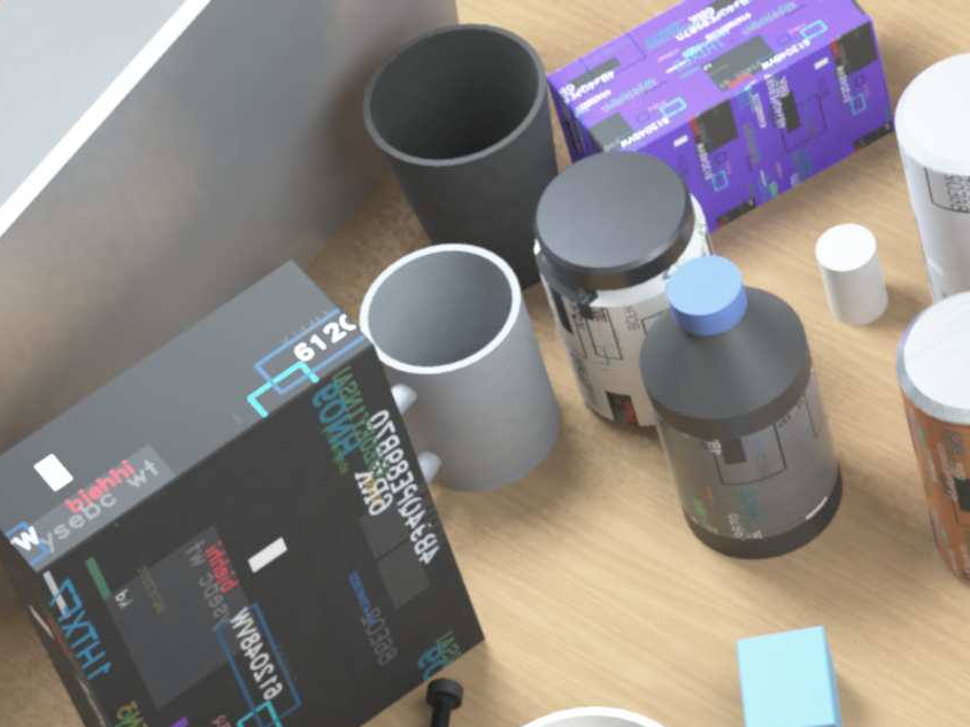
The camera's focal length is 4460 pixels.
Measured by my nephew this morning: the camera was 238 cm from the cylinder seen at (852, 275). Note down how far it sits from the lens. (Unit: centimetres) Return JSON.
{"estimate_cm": 238}
